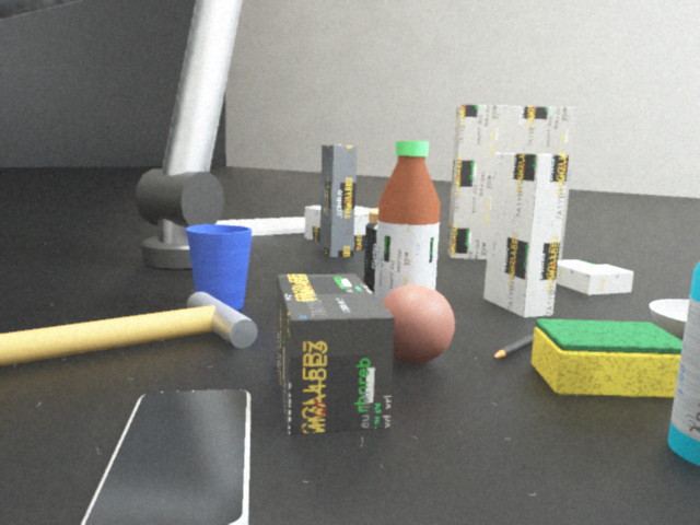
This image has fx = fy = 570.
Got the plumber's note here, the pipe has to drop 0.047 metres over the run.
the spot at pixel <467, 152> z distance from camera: 0.94 metres
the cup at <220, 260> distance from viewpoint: 0.6 metres
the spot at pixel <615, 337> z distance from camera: 0.44 metres
